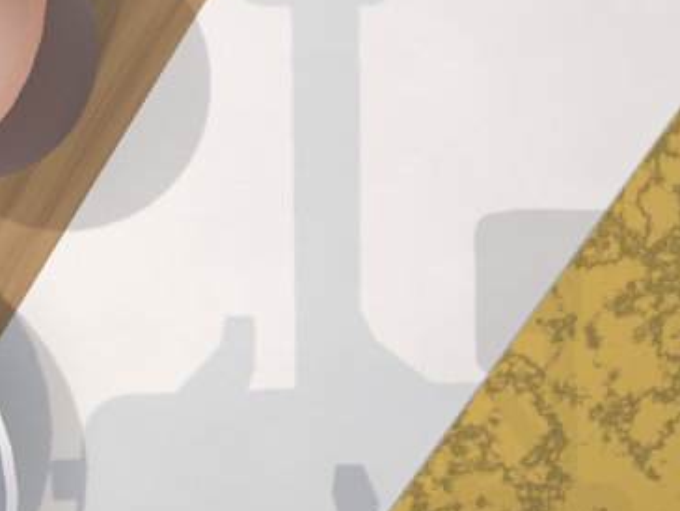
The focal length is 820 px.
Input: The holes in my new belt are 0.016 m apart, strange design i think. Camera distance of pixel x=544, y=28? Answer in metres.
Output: 0.281 m, roughly.
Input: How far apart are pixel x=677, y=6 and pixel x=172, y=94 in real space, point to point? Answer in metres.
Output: I get 0.171 m.
